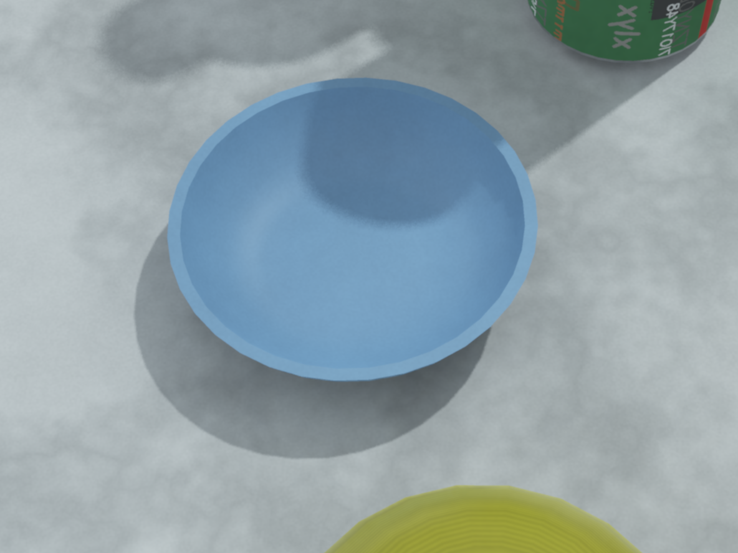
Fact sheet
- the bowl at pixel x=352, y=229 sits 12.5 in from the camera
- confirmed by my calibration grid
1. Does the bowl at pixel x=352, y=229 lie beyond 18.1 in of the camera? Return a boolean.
False
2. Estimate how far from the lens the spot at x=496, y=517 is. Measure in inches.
The depth is 8.6 in.
